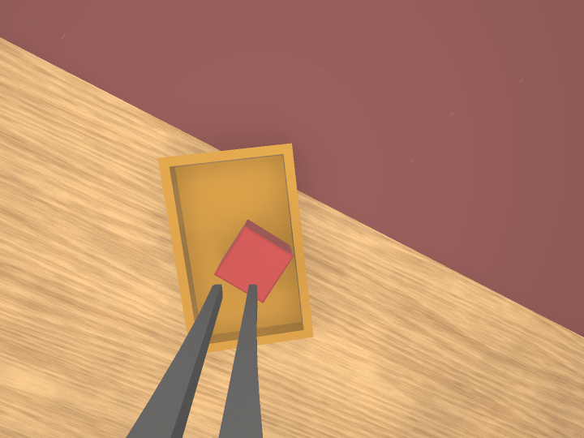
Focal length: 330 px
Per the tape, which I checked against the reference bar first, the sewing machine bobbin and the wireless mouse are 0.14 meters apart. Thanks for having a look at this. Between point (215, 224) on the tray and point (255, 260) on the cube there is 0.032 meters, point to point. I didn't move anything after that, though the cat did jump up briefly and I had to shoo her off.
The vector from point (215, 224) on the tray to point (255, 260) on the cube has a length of 0.032 meters.
